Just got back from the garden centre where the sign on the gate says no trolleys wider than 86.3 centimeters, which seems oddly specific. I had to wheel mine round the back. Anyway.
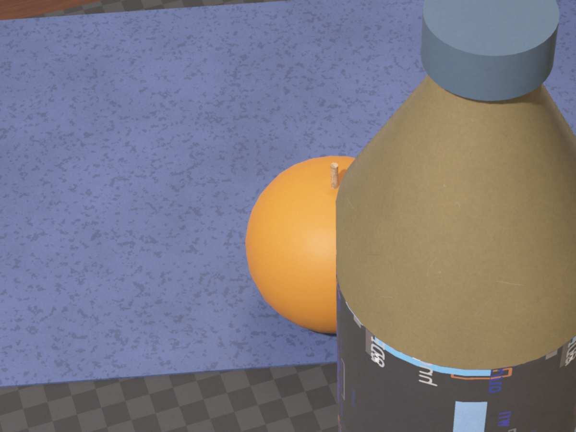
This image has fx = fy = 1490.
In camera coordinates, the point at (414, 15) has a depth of 65.4 centimeters.
